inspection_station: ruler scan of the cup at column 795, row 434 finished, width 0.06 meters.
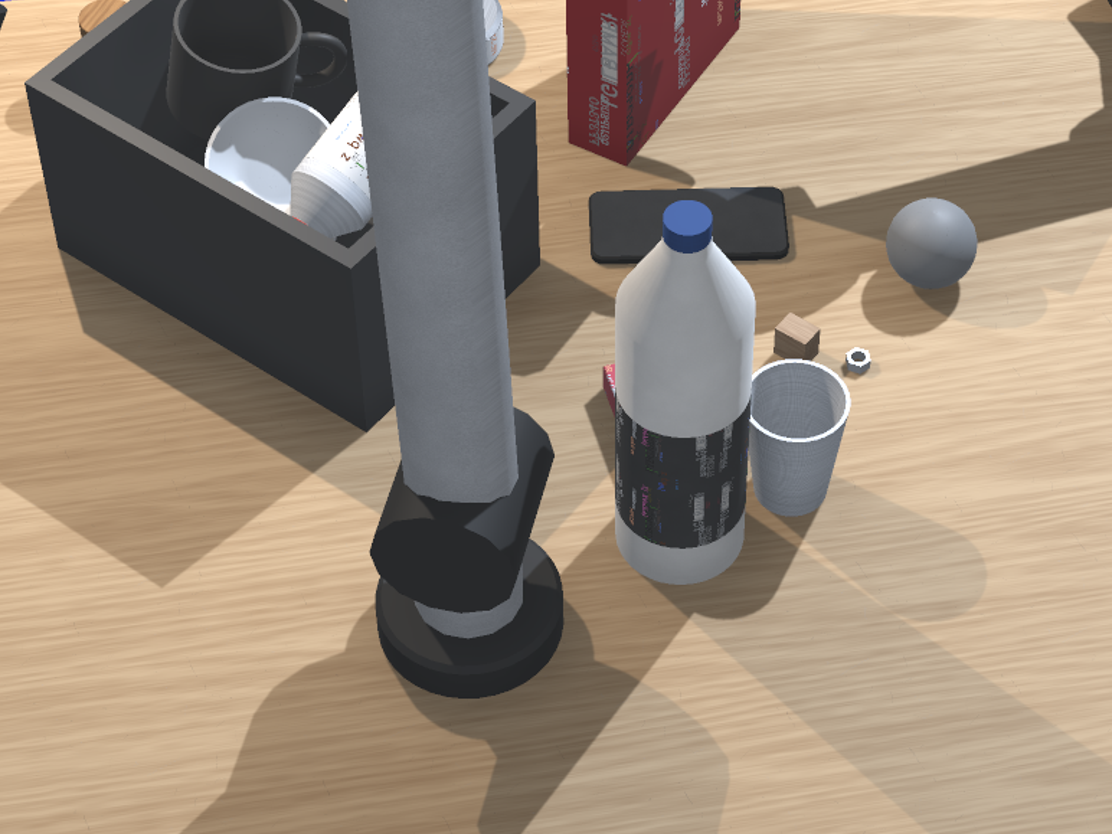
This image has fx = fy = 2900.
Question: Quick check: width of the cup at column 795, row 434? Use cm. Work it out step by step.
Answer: Actual span = 6.0 cm, as given
There's nothing to calculate: the width is 6.0 cm.
